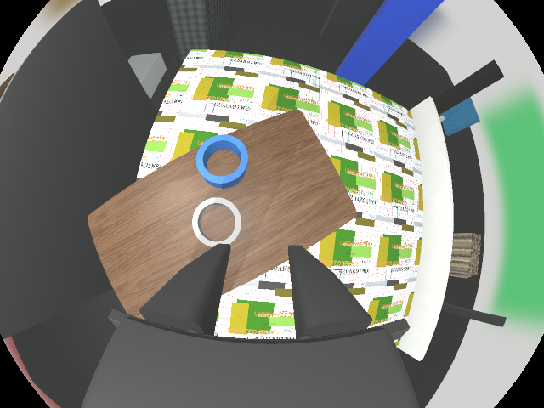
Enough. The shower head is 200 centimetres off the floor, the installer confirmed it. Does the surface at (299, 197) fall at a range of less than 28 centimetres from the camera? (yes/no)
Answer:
No.
